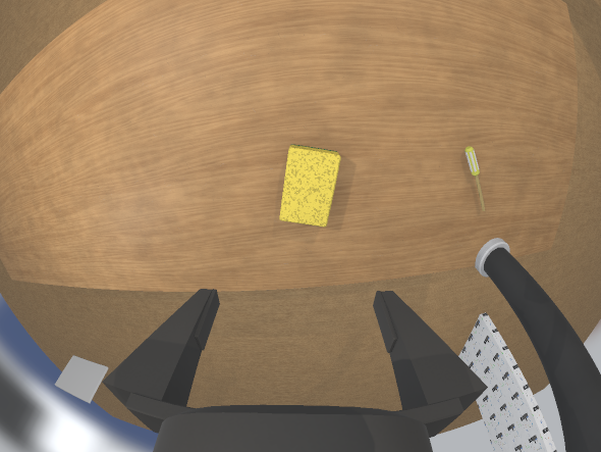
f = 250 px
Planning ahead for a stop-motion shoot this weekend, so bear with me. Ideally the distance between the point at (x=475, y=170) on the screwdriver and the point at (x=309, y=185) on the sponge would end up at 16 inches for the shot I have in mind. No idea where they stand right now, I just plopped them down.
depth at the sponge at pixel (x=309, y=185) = 14 inches
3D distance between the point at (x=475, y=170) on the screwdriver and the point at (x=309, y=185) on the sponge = 11.3 inches
